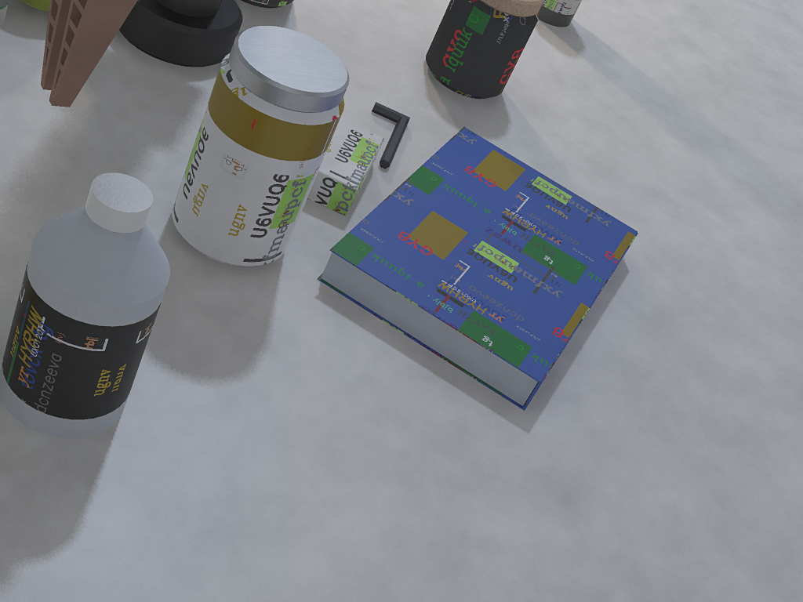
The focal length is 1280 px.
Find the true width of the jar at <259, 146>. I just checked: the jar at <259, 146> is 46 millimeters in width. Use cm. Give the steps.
True size ~ 4.6 cm (as stated)
So the width is 4.6 cm.
